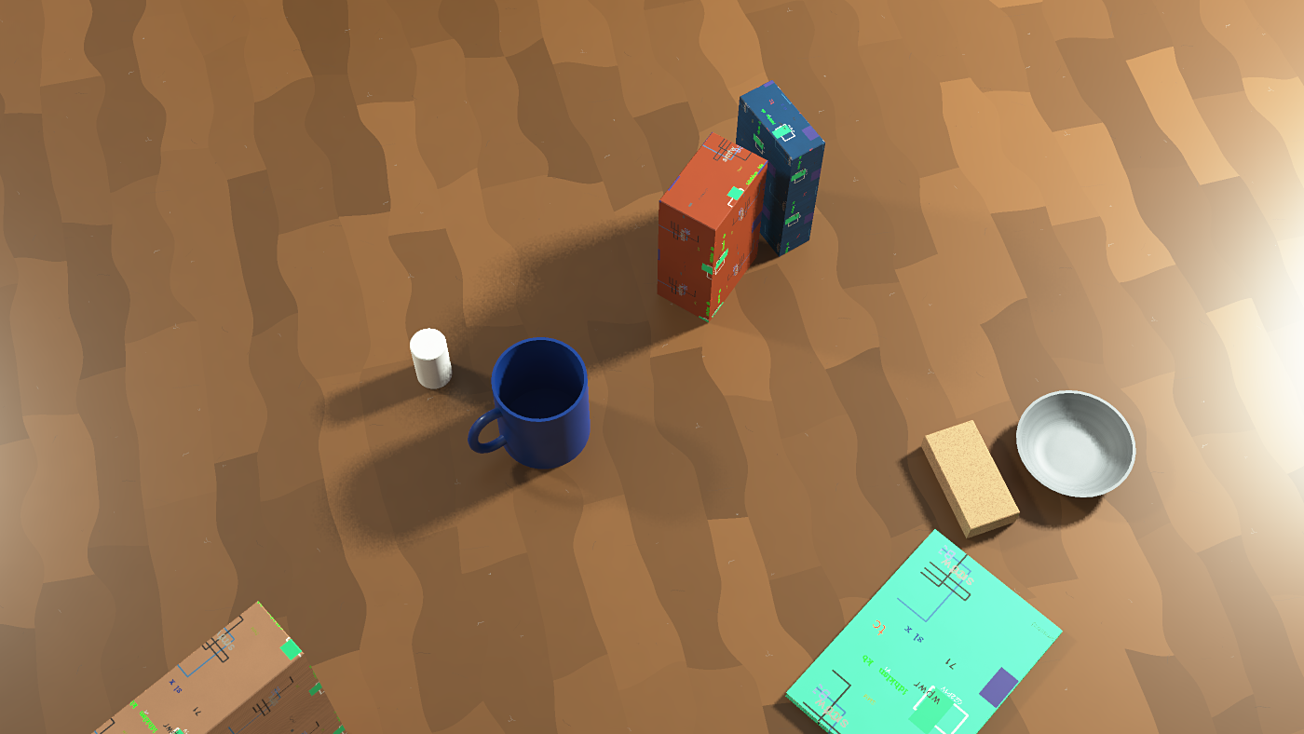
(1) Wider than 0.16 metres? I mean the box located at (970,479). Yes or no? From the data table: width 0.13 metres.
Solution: no
